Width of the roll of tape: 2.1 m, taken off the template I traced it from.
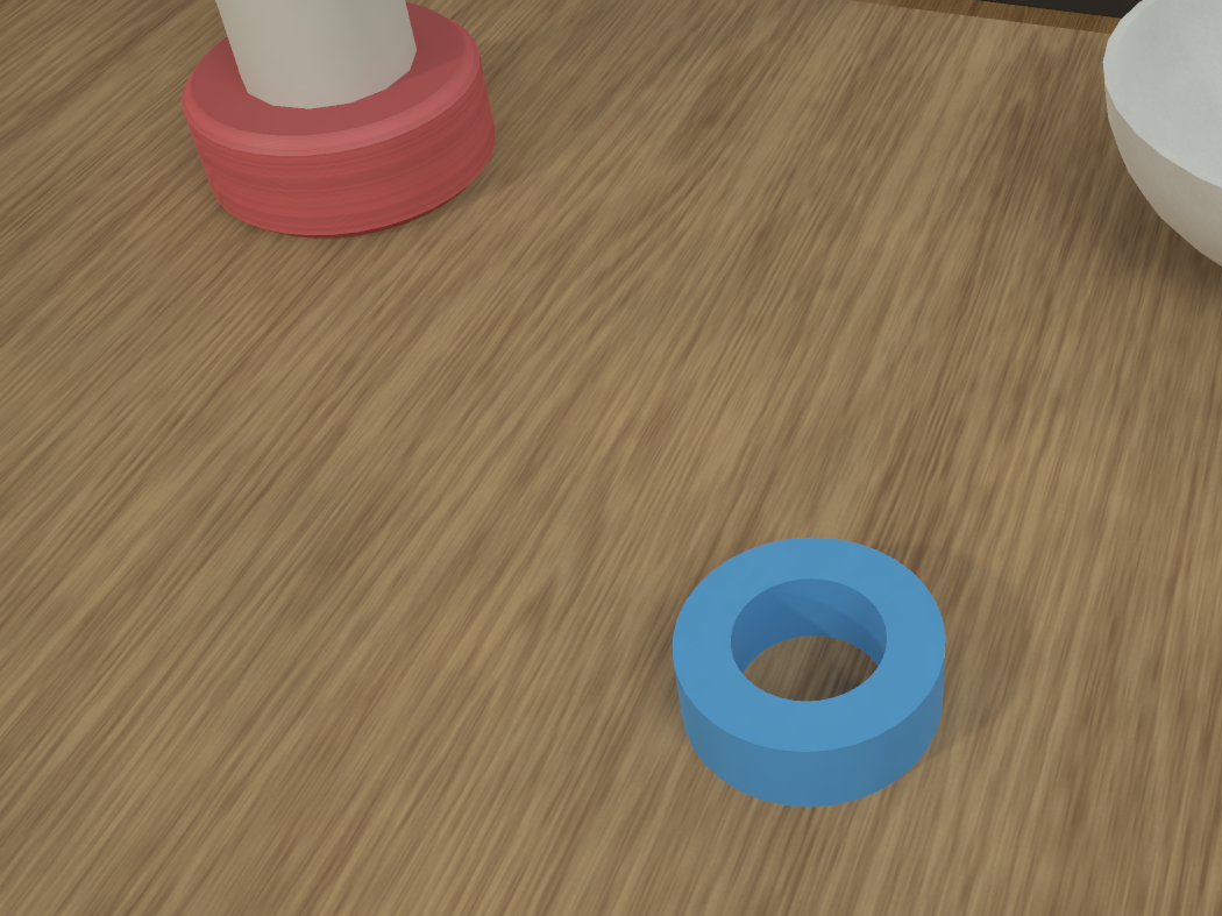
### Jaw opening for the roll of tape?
I think there's been a mix-up: it looks like 2.1 inches, not 2.1 m.

